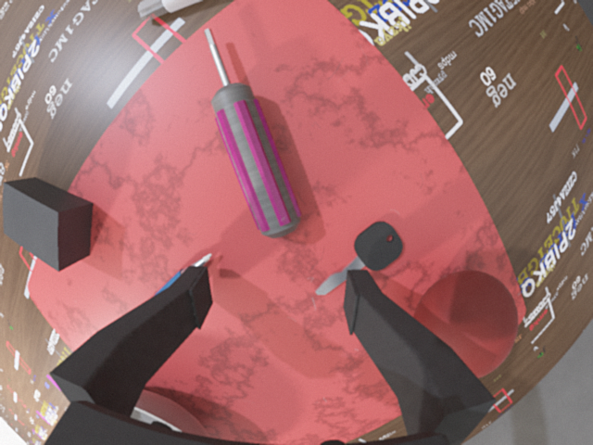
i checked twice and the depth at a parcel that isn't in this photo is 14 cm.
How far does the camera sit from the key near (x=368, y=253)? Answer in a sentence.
That's 12.7 cm.
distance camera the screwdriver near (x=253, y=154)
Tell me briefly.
Looks like 10.2 cm.
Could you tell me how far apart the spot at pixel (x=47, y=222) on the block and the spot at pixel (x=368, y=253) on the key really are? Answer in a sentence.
It comes to 17 cm.
